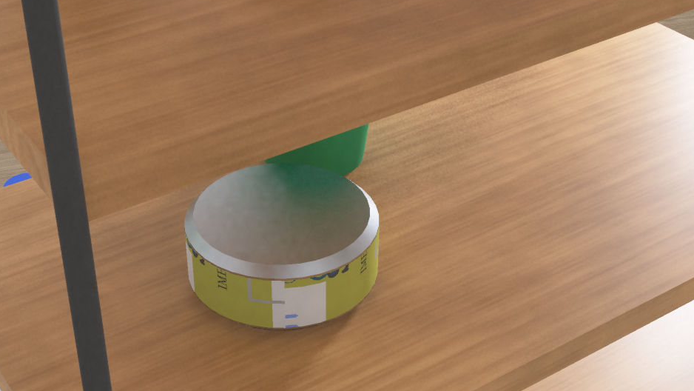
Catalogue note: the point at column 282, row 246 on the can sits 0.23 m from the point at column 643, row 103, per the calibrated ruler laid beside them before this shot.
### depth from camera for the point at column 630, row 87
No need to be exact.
0.56 m

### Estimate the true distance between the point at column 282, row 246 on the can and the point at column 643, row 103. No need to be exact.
0.23 m

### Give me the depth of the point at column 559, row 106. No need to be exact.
0.55 m

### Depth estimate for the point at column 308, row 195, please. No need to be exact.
0.43 m

